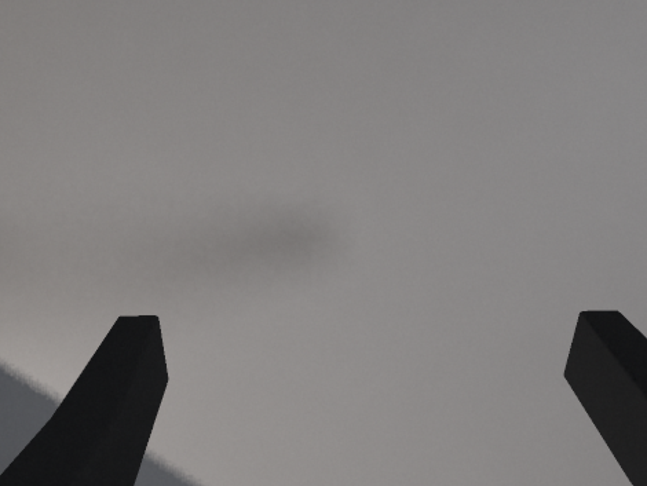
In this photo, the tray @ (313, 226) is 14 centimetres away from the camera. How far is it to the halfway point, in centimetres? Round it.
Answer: 7
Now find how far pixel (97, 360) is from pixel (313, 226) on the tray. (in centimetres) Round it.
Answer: 7
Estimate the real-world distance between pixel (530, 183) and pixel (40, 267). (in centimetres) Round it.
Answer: 13
